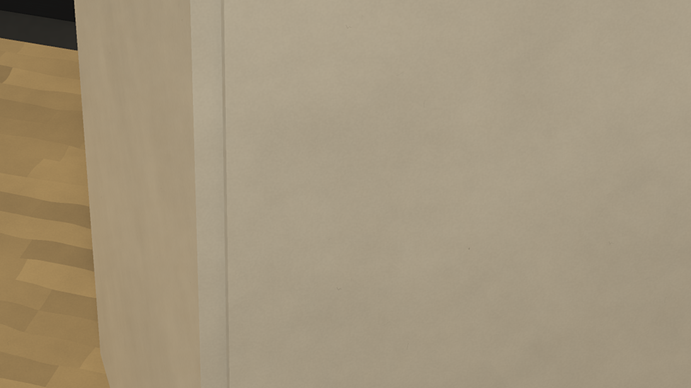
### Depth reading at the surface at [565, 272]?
approximately 50 centimeters

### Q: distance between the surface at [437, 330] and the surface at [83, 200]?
approximately 40.6 centimeters

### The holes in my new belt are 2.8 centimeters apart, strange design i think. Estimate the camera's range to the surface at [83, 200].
approximately 86.4 centimeters

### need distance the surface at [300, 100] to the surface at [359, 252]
approximately 5.8 centimeters

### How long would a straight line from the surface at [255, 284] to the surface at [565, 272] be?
approximately 10.1 centimeters

